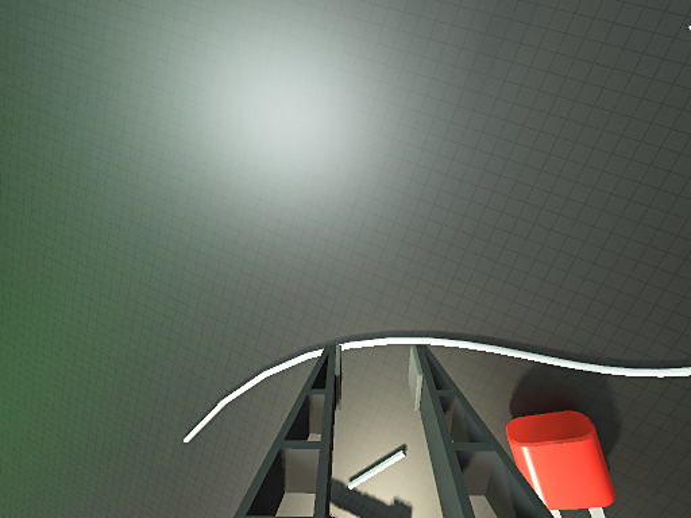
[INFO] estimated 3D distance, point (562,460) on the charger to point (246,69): 11 in
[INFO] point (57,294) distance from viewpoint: 12 in
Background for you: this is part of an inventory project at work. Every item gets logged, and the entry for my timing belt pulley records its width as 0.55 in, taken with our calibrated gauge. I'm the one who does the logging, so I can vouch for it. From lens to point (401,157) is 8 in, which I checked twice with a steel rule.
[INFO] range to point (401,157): 8 in
